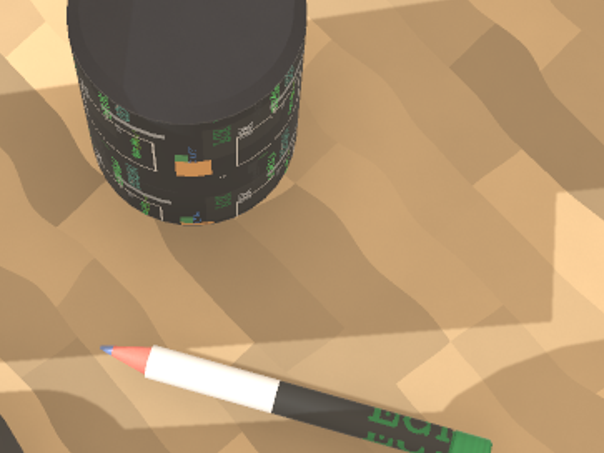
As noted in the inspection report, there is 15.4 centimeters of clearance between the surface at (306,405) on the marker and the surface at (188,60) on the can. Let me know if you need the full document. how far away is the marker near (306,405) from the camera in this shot 69.4 centimeters.
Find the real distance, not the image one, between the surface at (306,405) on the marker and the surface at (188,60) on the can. 15.4 centimeters.
